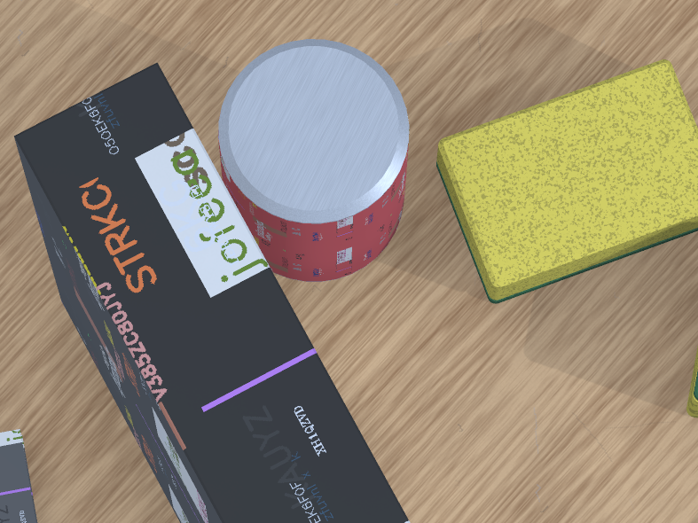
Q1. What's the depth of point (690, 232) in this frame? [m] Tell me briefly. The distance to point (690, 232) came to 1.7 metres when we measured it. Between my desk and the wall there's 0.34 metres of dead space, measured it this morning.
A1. The depth is 1.7 metres.

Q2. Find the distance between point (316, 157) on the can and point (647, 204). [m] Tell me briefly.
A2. It comes to 0.16 metres.

